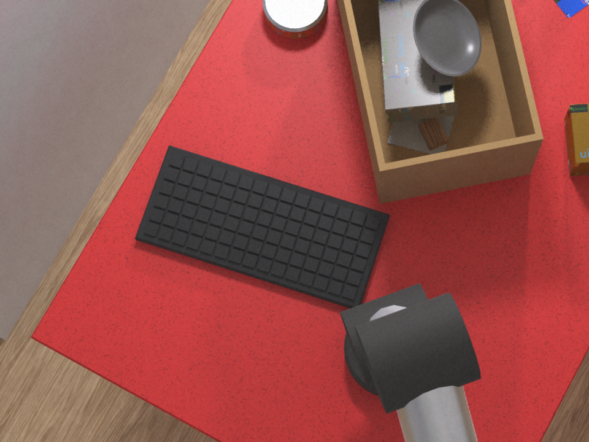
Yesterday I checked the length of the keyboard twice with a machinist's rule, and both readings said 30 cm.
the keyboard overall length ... 30 cm.
